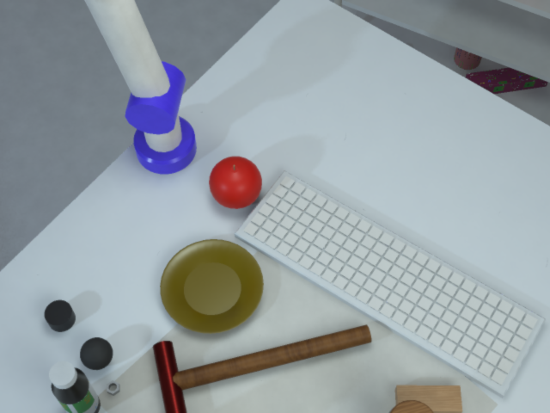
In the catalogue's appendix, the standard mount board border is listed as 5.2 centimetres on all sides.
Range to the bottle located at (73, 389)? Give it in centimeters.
103.1 cm

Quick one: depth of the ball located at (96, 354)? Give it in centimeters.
112.3 cm

